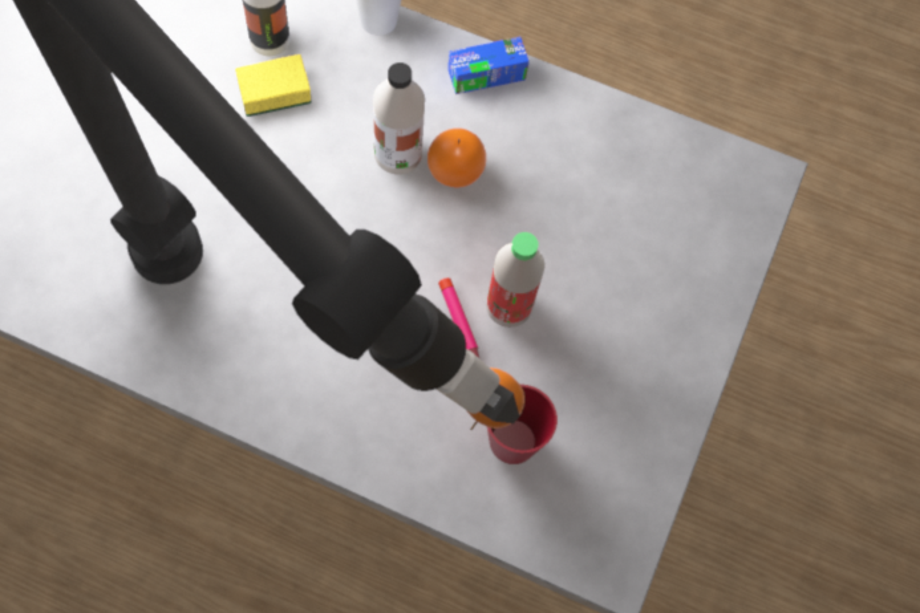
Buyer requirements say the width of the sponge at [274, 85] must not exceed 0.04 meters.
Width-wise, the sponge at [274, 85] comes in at 0.09 meters.
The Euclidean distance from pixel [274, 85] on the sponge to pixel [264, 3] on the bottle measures 0.11 meters.
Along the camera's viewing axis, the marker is 1.44 meters out.
